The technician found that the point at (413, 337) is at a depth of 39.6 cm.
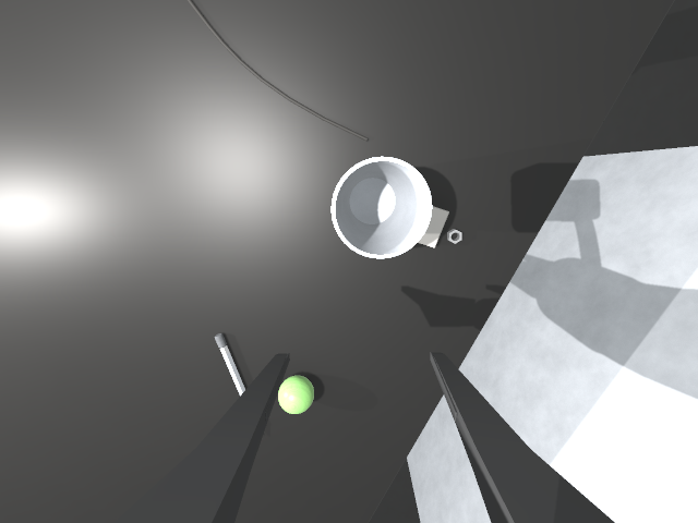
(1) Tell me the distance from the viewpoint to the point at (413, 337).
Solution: Depth: 39.6 cm.
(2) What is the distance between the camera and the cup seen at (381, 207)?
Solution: Depth: 34.7 cm.
